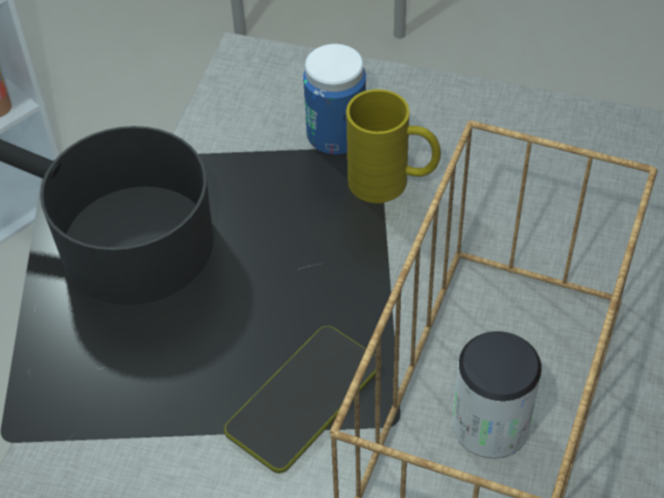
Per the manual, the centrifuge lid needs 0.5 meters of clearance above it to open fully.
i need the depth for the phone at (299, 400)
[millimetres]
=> 1161
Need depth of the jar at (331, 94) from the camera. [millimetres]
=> 1299
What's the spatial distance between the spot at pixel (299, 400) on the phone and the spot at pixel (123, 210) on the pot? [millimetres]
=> 321
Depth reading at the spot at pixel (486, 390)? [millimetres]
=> 1044
